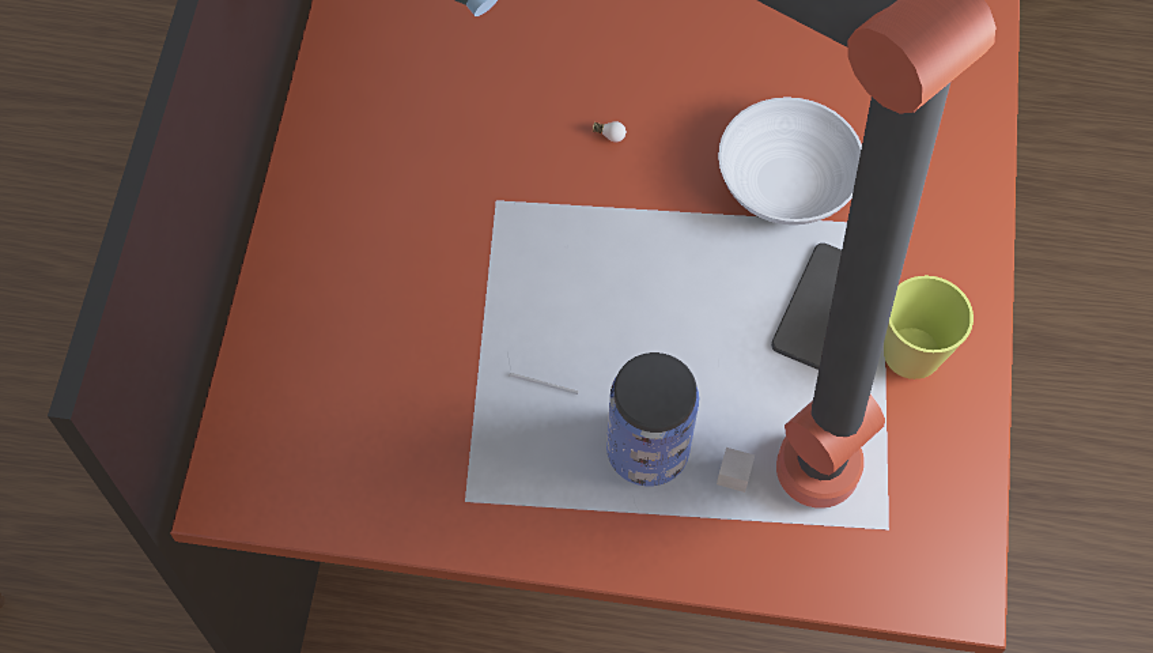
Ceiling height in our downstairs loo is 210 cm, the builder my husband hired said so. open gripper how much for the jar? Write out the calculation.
Depth ≈ 155.4 cm
Edges: (609, 416), (695, 422)
Size in pixels = sqrt((695 - 609)^2 + (422 - 416)^2) = 86 px
Focal length ≈ 1620 px
Physical size = depth * size in pixels / focal length = 155.4 * 86 / 1620 = 8.2 cm
